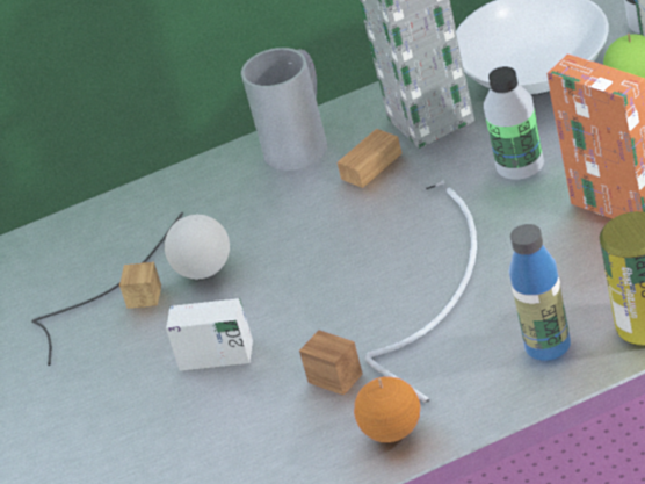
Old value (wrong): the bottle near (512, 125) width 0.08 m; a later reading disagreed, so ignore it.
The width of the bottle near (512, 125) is 0.05 m.
